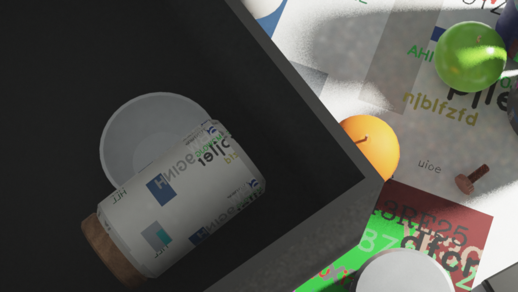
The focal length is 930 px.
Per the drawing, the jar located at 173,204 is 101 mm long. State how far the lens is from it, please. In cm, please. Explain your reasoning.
Real size ≈ 10.1 cm, as given
Endpoints: (102, 260), (243, 150)
Size in pixels = sqrt((243 - 102)^2 + (260 - 150)^2) = 179 px
Distance from the camera = focal length * real size / size in pixels = 930 * 10.1 / 179 = 52.5 cm
